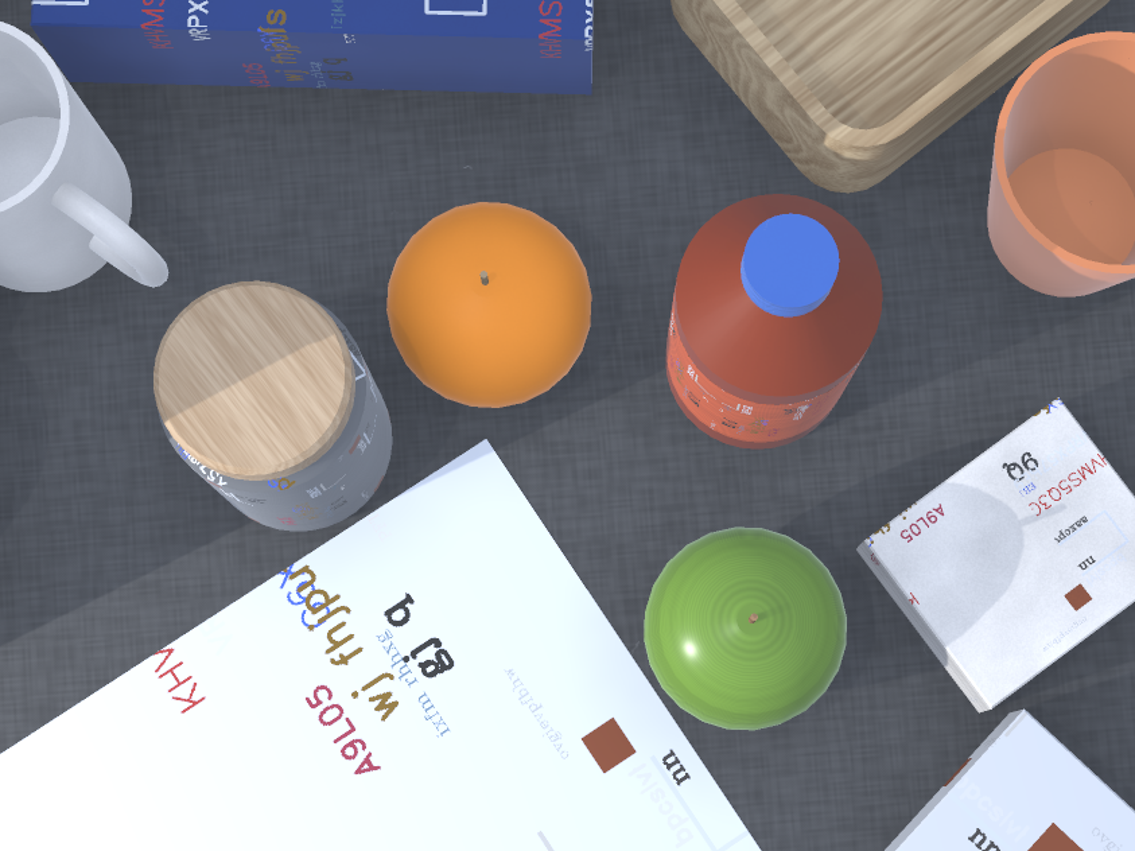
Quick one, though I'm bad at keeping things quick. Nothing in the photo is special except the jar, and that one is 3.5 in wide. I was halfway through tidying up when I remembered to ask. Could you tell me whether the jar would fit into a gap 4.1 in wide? Yes.
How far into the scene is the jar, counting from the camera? That's 35.5 in.
